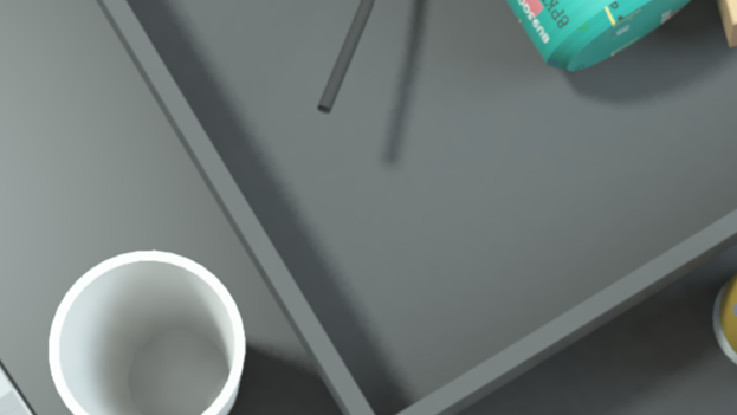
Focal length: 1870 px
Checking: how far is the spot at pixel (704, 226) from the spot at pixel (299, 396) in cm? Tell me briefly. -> The distance is about 18.1 cm.
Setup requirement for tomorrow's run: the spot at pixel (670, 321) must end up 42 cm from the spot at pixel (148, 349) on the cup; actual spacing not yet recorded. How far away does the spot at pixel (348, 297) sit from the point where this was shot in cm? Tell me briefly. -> Roughly 76.3 cm from the viewpoint.
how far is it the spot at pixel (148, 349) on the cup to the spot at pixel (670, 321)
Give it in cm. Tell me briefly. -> It's about 21.3 cm.
